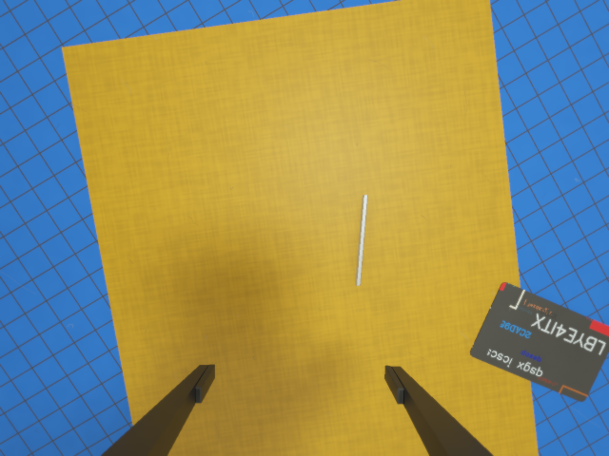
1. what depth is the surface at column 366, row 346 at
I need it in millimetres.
about 205 mm
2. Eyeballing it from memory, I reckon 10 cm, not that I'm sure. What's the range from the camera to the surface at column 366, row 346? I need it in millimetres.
about 205 mm
